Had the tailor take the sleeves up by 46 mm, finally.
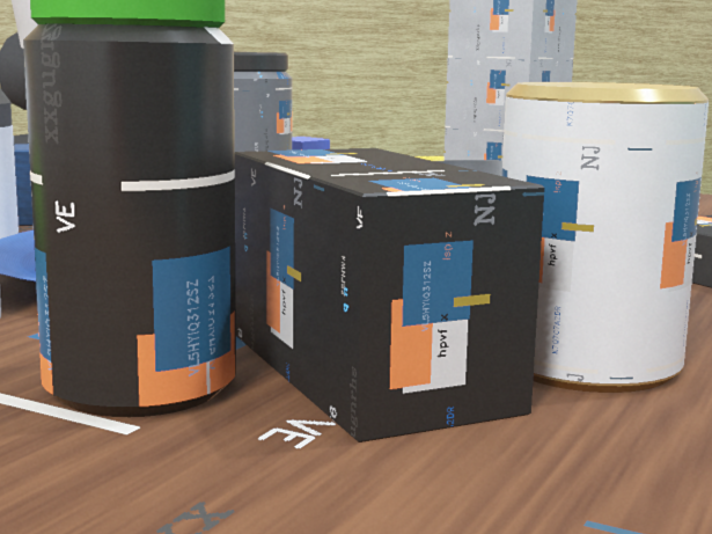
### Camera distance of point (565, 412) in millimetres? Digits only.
339

